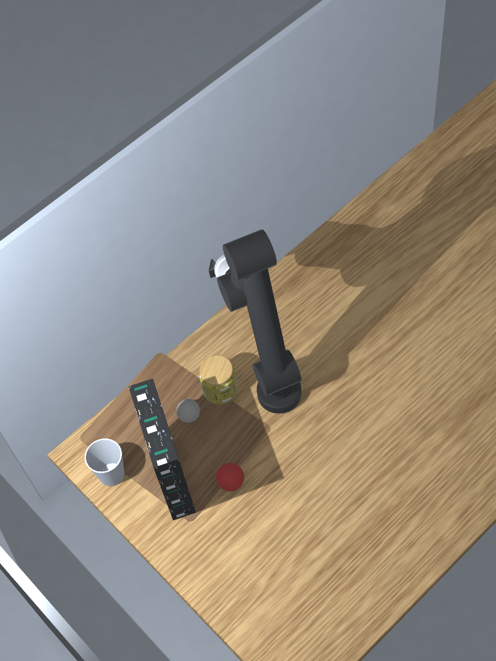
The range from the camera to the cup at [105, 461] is 2.58 meters.
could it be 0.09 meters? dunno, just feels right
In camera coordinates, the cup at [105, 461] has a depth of 2.58 meters.
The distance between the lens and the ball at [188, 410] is 2.59 meters.
